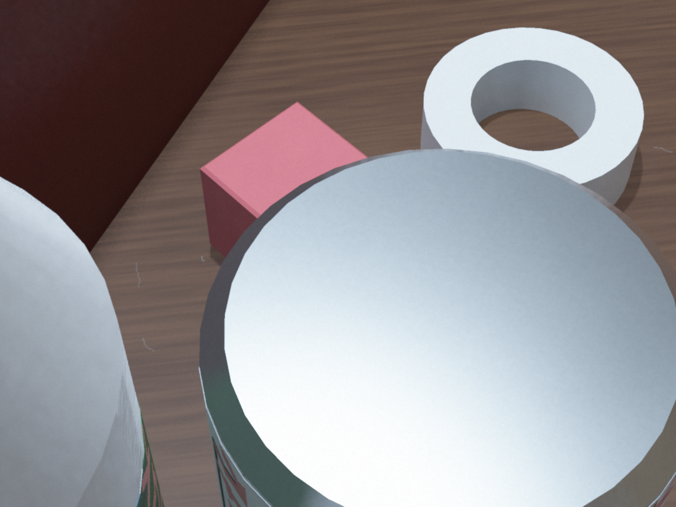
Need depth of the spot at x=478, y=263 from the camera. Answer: 19.8 cm.
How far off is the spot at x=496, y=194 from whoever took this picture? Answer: 20.6 cm.
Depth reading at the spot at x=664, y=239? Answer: 33.9 cm.
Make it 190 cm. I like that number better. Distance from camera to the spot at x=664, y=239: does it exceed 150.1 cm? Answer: Nope.
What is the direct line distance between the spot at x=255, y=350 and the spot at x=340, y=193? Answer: 3.1 cm.
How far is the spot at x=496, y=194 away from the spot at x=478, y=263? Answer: 1.4 cm.
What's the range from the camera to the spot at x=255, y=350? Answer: 18.9 cm.
